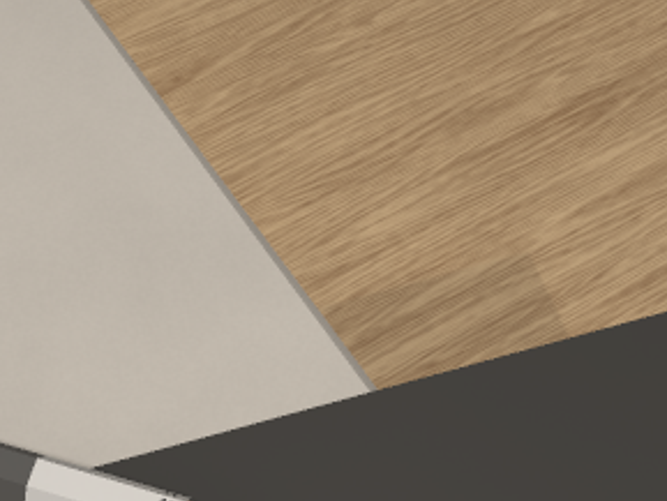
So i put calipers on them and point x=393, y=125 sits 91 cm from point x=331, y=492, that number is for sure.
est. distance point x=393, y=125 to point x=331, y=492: 91 cm.
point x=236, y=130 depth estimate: 107.2 cm.
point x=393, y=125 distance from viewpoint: 108.4 cm.
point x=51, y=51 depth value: 21.5 cm.
